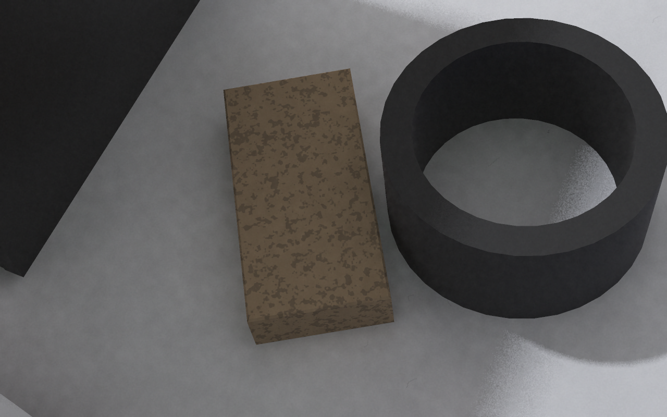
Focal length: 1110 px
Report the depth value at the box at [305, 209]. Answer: Around 403 mm.
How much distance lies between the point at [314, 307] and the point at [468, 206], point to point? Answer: Around 78 mm.
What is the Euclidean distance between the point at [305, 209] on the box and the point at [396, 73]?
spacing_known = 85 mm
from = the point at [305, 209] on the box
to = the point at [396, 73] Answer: 85 mm.
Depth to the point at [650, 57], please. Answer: Around 447 mm.
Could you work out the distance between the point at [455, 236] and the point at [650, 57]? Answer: Around 142 mm.
